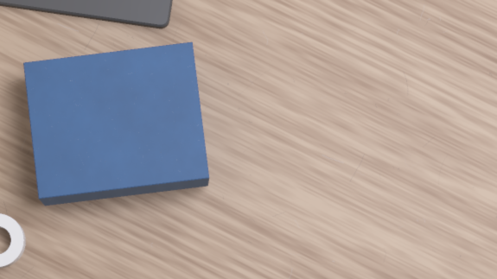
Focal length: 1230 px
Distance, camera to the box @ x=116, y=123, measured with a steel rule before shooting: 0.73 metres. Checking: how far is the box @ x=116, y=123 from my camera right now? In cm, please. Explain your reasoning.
Depth ≈ 73.0 cm (given)
There's nothing to calculate: the depth is 73.0 cm.
